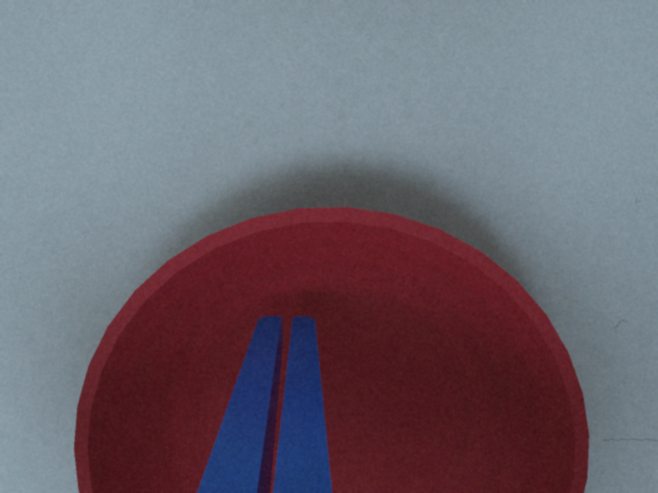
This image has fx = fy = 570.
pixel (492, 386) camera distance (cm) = 14
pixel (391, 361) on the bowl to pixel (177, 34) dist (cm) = 9
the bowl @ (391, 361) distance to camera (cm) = 14
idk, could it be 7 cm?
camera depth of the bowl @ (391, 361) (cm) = 14
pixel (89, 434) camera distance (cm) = 12
